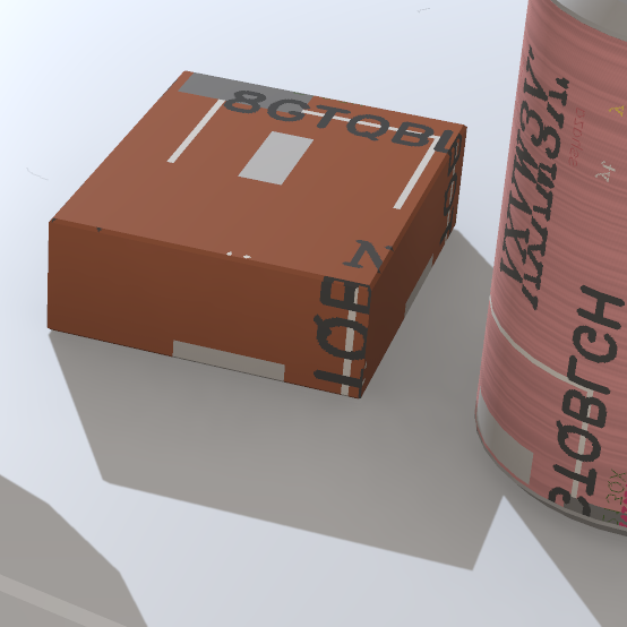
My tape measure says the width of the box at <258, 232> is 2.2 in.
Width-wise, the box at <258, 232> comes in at 2.2 in.
